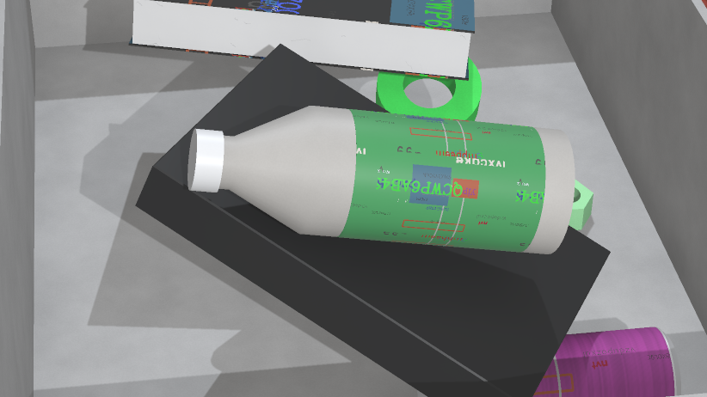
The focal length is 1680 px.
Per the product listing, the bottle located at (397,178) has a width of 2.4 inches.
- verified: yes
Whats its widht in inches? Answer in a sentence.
The width across the bottle located at (397,178) works out to 2.4 inches.

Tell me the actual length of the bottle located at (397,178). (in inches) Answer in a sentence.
The true length of the bottle located at (397,178), not its pixel size, is 7.2 inches.

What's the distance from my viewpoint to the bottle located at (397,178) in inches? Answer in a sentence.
The bottle located at (397,178) has a depth from the camera of 30.8 inches.

